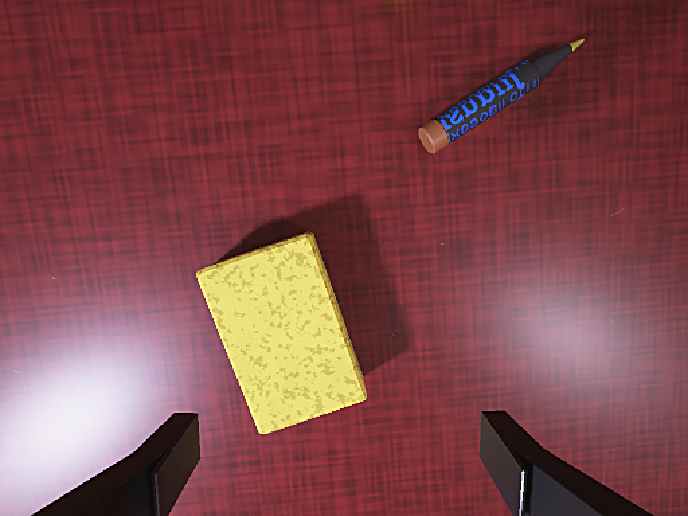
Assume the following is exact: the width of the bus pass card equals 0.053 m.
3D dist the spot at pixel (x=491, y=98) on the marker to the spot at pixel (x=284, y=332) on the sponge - 0.182 m.
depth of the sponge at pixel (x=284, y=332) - 0.212 m.
